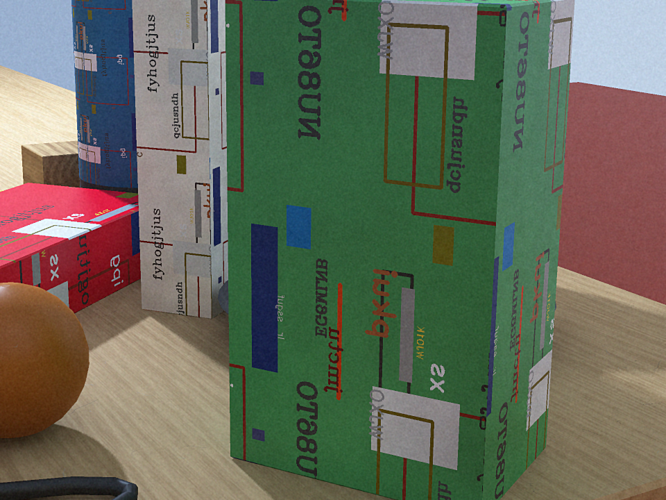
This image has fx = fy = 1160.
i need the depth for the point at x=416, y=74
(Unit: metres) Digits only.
0.348
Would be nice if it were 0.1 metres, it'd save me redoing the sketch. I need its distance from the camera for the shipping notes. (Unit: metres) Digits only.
0.348
